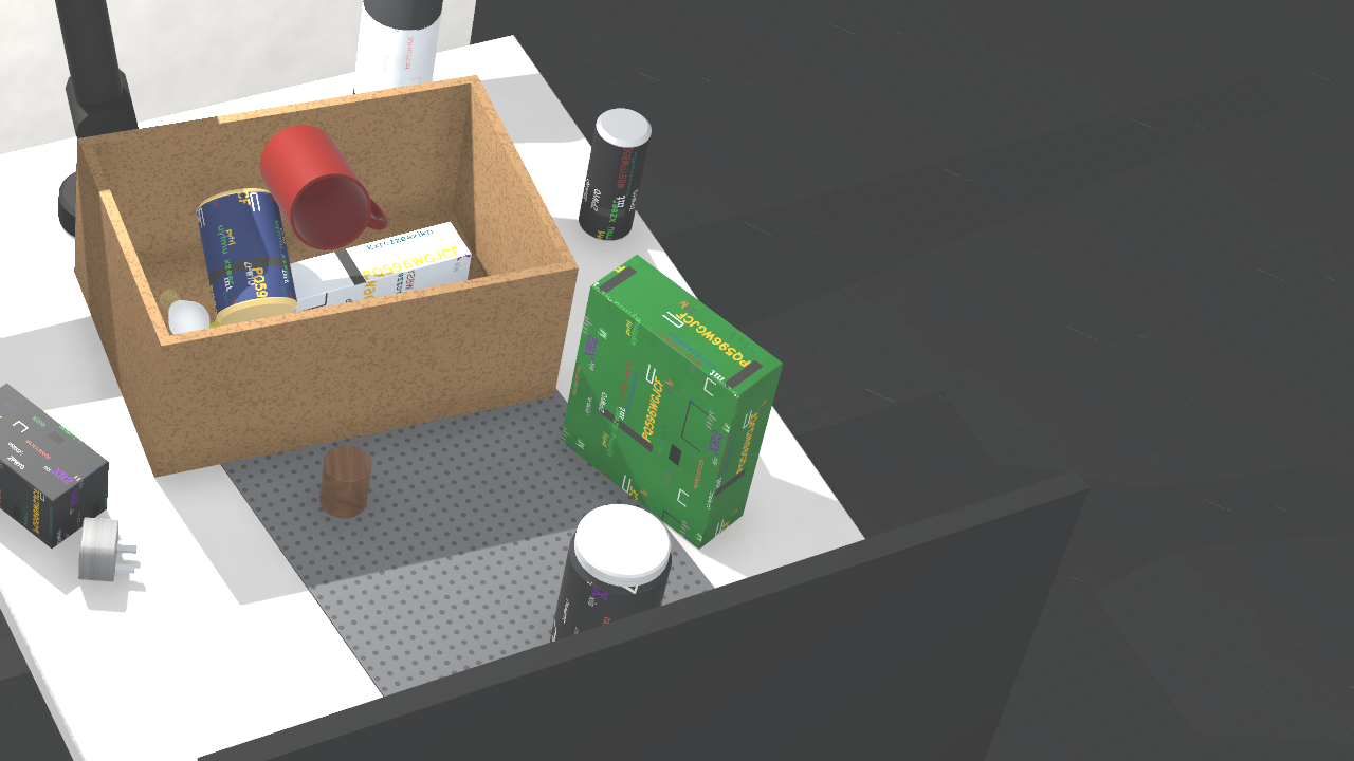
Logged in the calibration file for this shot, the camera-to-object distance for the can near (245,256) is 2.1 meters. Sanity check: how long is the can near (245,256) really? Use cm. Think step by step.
Distance from the camera ~ 210.0 cm (your figure)
Edges: (234, 190), (258, 318)
Apparent size = sqrt((258 - 234)**2 + (318 - 190)**2) = 130 px
Focal length ~ 3140 px
Actual size = distance from the camera * apparent size / focal length = 210.0 * 130 / 3140 = 8.7 cm
